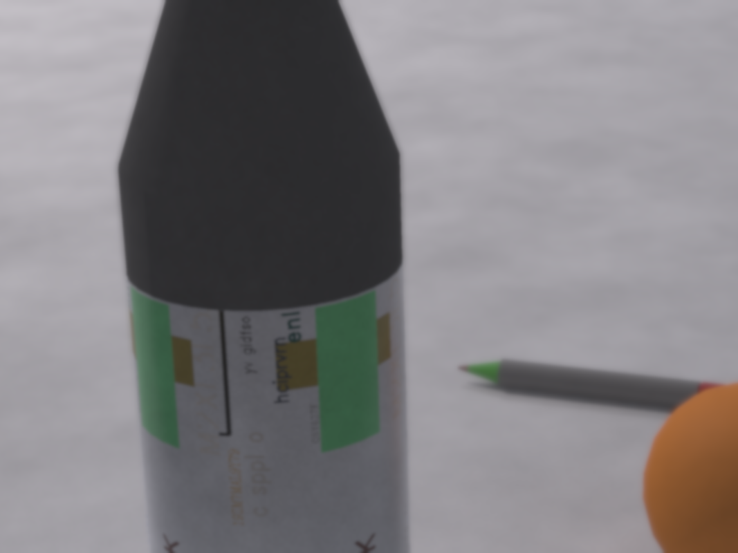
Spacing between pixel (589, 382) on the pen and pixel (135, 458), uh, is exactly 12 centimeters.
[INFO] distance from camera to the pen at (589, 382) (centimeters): 44.9
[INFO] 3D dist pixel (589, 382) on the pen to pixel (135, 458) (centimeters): 12
